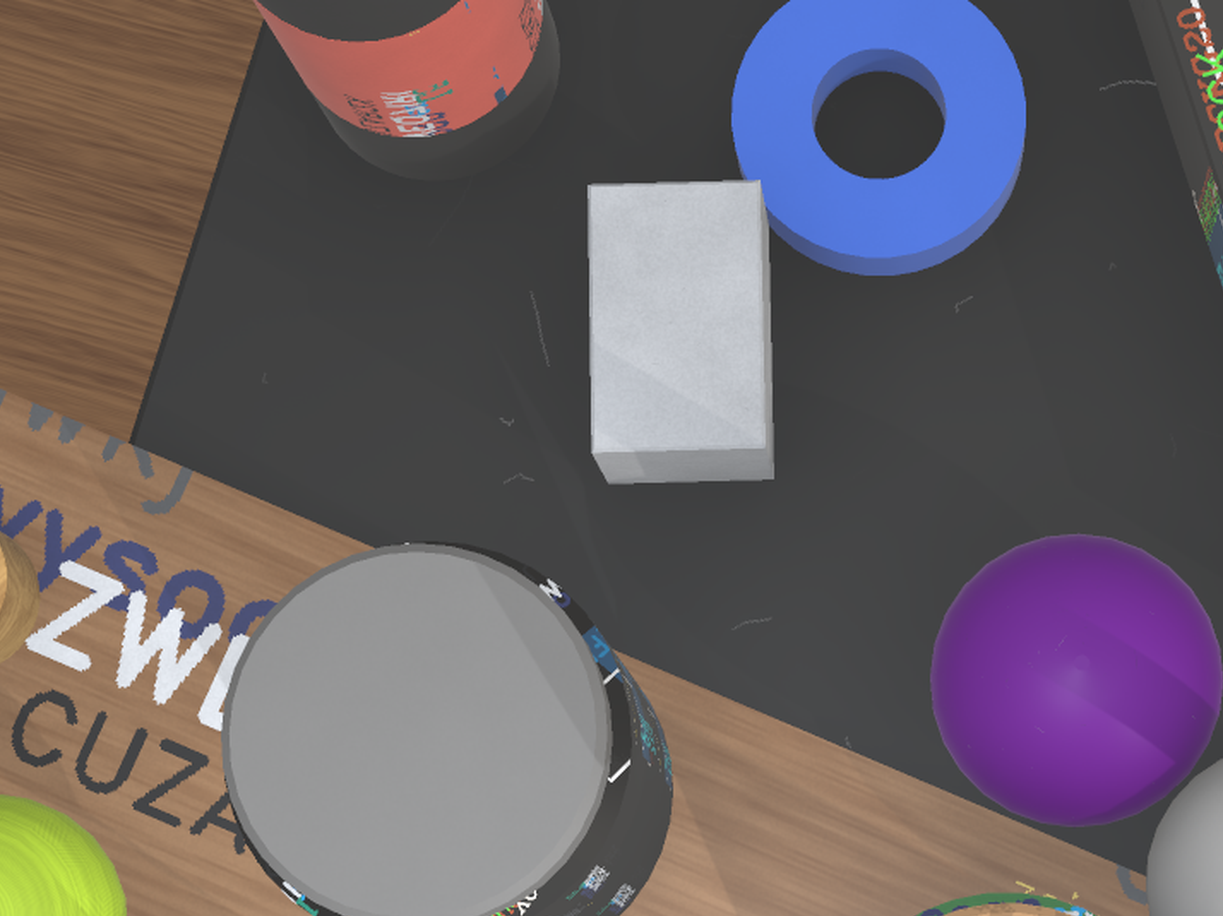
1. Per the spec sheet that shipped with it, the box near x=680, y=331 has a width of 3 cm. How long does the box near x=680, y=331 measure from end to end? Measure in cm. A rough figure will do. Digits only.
5
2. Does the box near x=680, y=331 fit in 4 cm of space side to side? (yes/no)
yes
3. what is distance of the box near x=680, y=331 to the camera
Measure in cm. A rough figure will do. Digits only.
59
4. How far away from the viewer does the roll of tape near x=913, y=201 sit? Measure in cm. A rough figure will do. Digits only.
61
